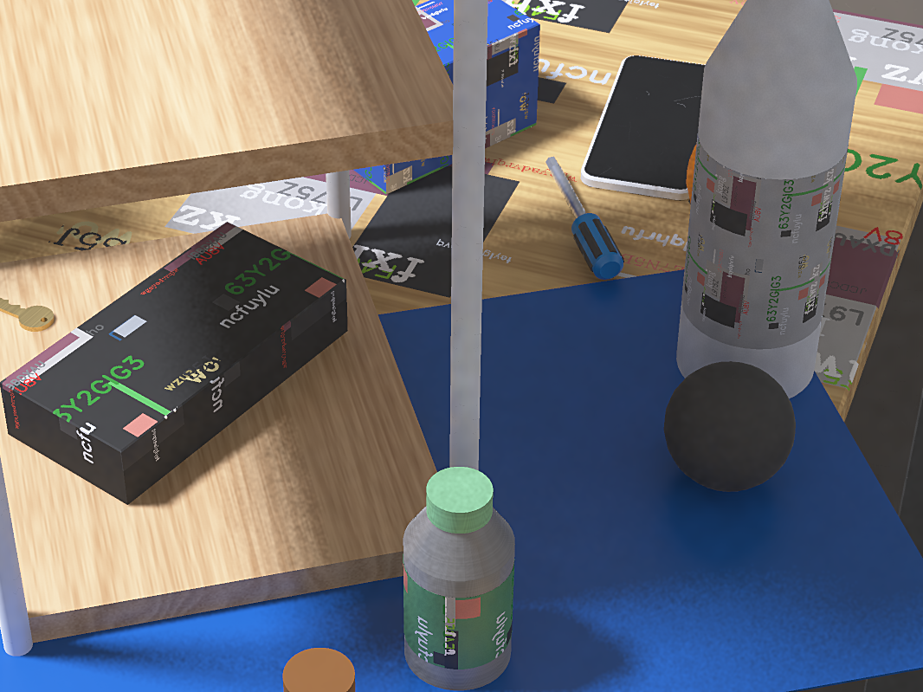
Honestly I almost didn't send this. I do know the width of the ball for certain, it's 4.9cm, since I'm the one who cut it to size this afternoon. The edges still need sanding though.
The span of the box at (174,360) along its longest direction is 13.6cm.
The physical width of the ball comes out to 4.9cm.
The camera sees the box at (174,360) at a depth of 84.1cm.
